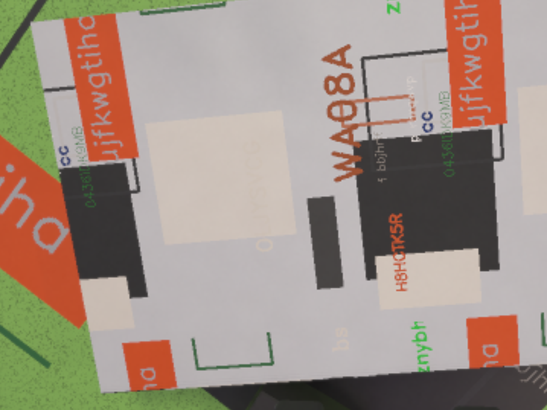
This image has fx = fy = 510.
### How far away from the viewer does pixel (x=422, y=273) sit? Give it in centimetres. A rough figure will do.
21 cm.

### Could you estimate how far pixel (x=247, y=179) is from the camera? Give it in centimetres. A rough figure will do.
22 cm.

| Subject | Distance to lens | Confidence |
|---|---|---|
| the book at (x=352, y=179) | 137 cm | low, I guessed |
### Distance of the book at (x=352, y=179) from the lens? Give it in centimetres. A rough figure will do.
21 cm.

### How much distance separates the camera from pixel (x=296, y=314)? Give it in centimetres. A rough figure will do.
23 cm.

